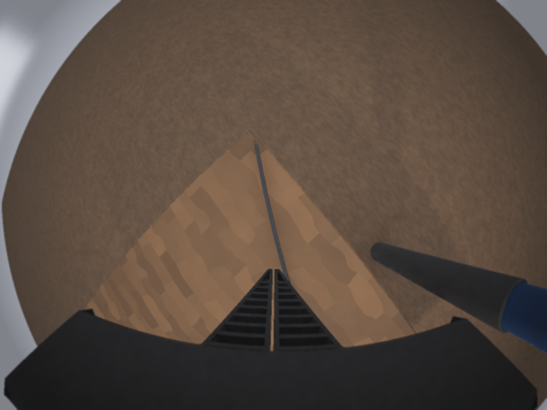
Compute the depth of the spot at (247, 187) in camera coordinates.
0.243 metres
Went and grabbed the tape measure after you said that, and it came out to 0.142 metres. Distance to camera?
0.142 metres
